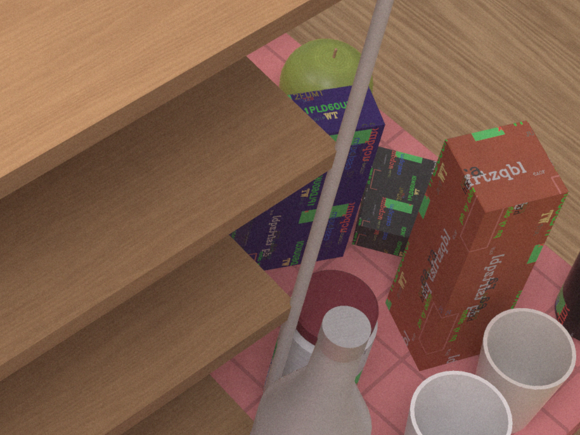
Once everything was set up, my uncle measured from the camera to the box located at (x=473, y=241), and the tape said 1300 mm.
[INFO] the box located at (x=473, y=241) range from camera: 1300 mm
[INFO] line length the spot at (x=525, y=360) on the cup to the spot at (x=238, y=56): 588 mm
